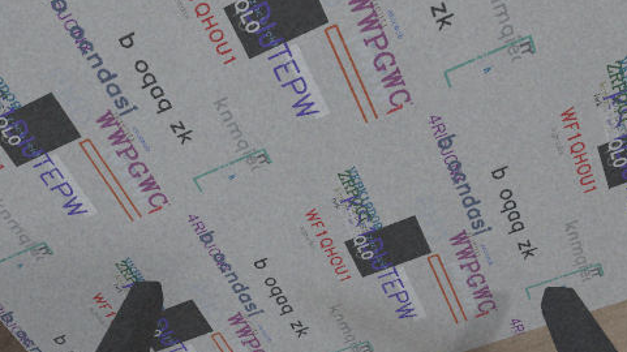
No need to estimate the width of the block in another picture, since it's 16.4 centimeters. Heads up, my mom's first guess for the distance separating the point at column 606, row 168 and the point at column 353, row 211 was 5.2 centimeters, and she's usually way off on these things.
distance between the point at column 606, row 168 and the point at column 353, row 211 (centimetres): 6.4
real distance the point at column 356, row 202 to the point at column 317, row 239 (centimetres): 1.5
